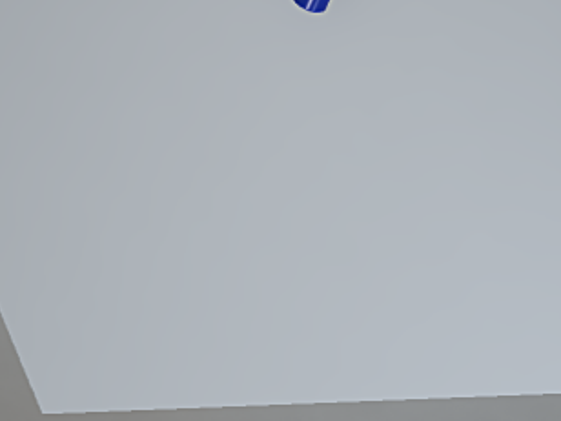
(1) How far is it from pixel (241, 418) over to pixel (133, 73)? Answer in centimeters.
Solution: That's roughly 148.3 cm.
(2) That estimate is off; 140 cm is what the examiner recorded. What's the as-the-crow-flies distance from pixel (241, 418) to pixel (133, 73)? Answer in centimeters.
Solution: 140 cm, as you mentioned.
